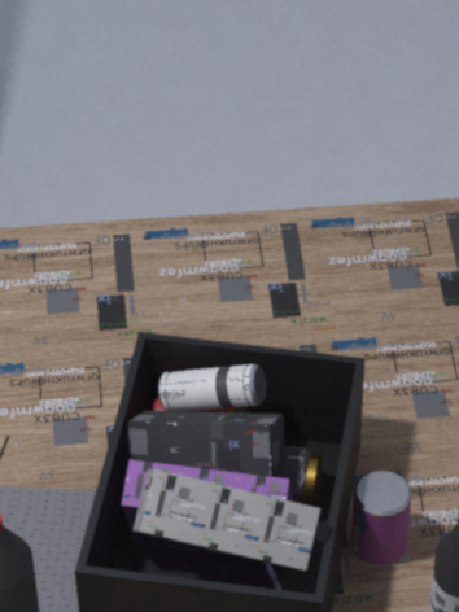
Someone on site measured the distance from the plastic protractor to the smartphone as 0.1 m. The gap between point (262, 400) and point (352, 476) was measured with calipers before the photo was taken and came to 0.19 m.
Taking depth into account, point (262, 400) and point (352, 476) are 0.19 m apart.
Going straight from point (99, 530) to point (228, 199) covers 2.15 m.
